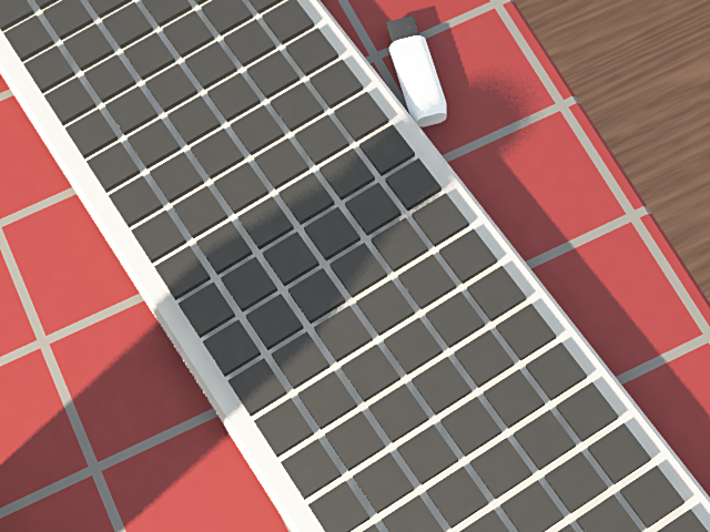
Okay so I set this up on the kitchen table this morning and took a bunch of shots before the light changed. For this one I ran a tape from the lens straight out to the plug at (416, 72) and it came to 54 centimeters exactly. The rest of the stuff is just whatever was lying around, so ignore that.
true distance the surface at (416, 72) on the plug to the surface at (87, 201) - 13.3 centimeters
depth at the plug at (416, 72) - 54 centimeters
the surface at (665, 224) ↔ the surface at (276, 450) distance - 78.3 centimeters
